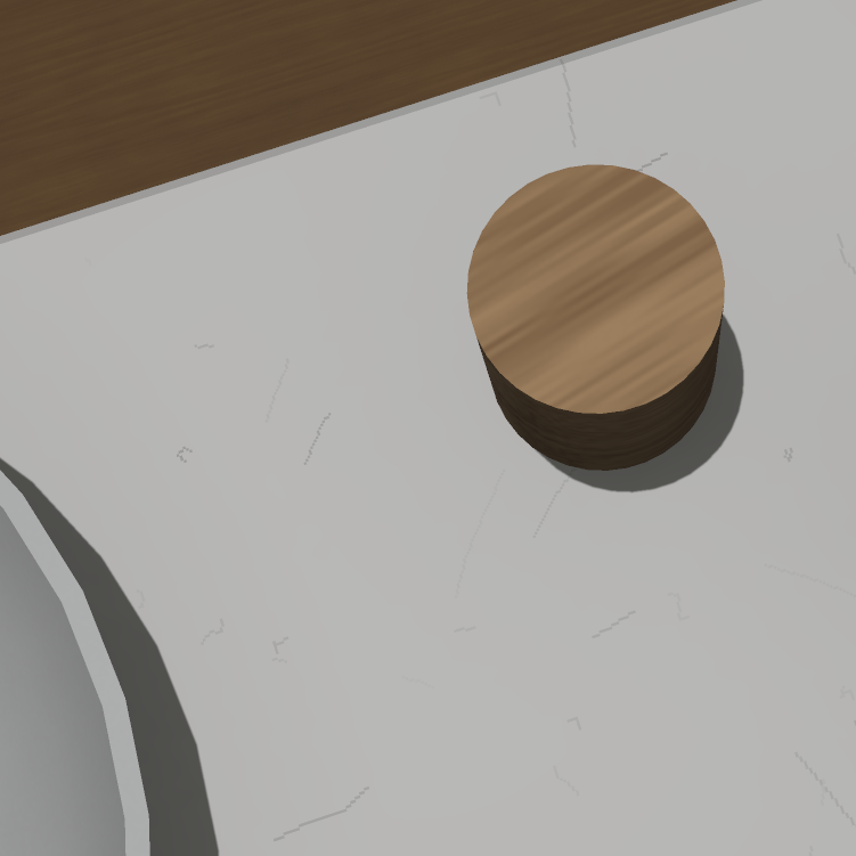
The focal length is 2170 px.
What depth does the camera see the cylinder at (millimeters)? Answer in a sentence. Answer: I'd say 276 mm.
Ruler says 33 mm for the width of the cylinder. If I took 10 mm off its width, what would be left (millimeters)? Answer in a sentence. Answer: It works out to 23 mm.
